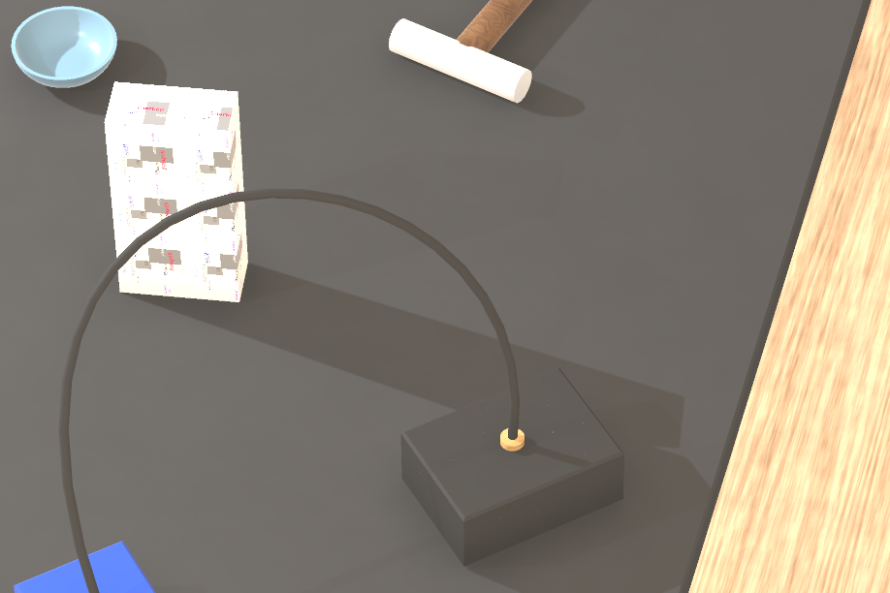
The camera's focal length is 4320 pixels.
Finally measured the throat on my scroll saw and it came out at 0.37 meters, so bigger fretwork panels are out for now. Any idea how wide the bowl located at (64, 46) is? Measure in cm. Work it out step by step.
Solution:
Distance: about 329.0 cm
Edges: (12, 47), (115, 47)
Apparent span = 115 - 12 = 103 px
Real span = distance * apparent span / focal length = 329.0 * 103 / 4320 = 7.8 cm
